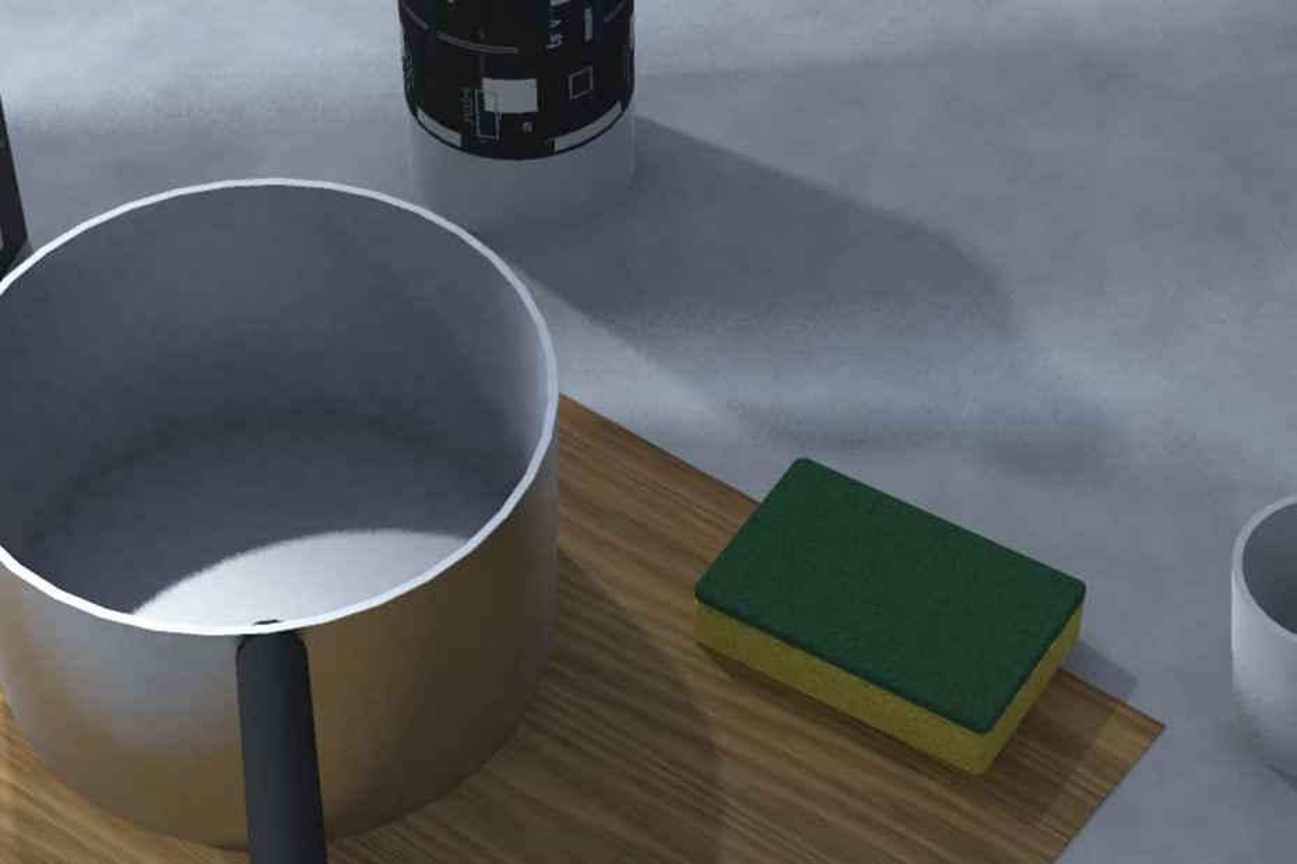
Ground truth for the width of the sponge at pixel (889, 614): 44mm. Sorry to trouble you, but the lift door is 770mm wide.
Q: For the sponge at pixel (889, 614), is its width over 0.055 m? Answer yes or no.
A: No.
